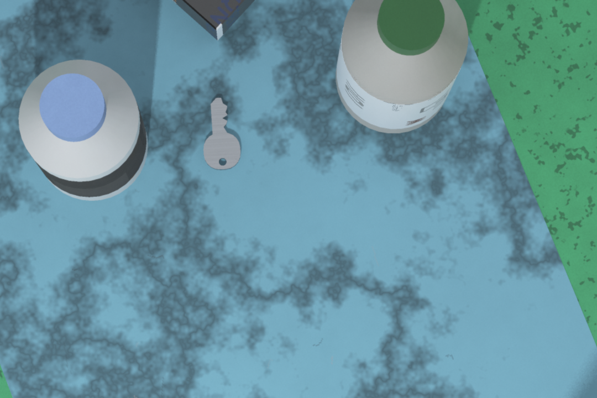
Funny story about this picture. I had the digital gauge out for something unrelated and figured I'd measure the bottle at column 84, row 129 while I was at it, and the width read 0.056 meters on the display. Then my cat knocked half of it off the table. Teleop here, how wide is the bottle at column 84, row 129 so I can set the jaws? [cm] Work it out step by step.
Physical size ≈ 5.6 cm (your figure)
So the width is 5.6 cm.
